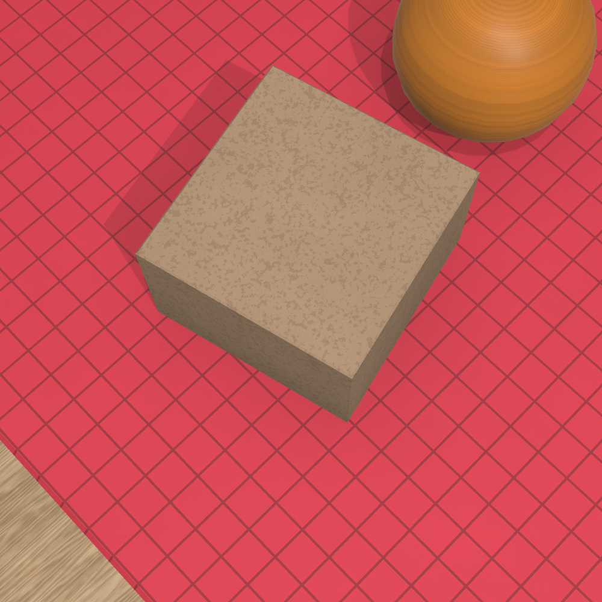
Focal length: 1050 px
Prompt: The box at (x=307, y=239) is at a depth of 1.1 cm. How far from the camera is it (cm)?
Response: I think there's been a mix-up: it looks like 37.4 cm, not 1.1 cm.

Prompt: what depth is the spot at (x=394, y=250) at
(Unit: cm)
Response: 37.2 cm

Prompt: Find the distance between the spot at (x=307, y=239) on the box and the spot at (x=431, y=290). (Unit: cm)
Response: 7.9 cm

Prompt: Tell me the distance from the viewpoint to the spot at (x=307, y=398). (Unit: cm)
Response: 41.3 cm

